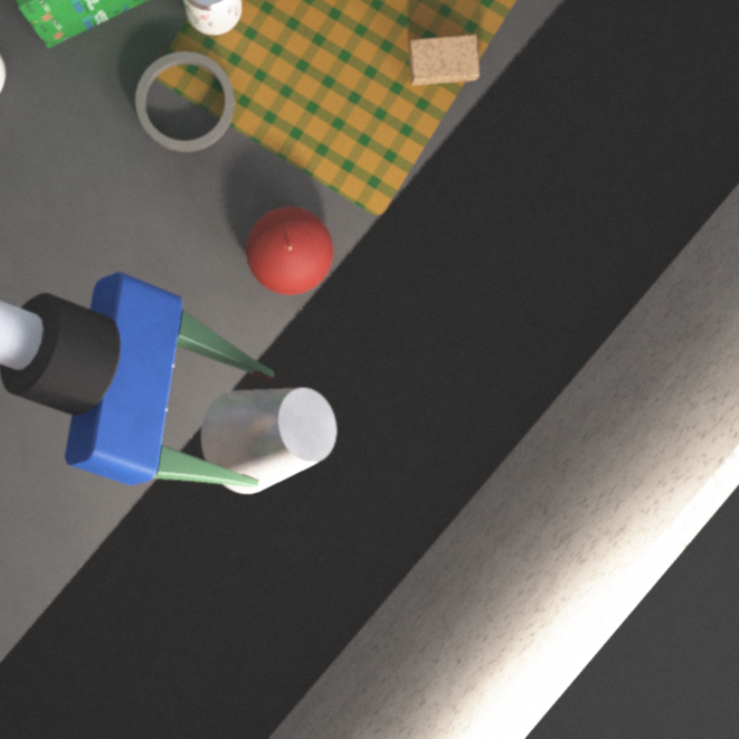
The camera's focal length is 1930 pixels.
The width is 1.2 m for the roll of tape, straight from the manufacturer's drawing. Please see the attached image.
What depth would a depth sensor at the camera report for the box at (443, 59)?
approx. 1.79 m
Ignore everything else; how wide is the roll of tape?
Roughly 0.09 m. The 1.2 m figure must have the wrong number or unit.
